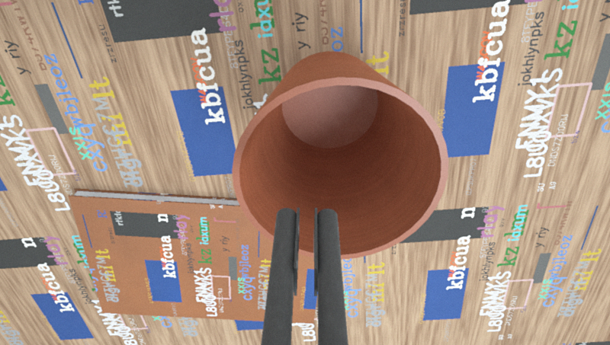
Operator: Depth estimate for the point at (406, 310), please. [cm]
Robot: 35
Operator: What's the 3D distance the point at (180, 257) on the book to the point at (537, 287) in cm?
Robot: 29
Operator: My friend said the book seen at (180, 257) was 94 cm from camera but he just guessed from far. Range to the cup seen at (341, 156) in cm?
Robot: 25
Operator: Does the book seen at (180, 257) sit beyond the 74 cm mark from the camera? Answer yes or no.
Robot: no
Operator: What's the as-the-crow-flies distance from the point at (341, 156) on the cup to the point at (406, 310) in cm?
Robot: 18
